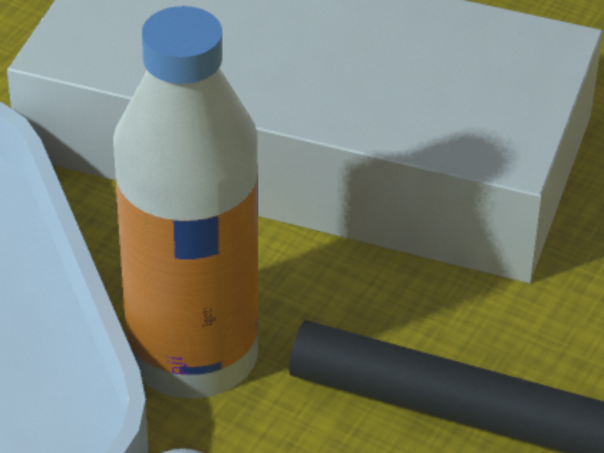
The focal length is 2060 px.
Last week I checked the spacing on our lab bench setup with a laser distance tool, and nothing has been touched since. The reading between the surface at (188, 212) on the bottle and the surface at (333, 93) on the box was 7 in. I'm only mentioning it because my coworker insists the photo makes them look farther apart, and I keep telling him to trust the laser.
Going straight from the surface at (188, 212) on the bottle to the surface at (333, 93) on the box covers 7 in.
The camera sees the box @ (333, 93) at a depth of 42 in.
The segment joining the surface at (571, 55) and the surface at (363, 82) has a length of 4 in.
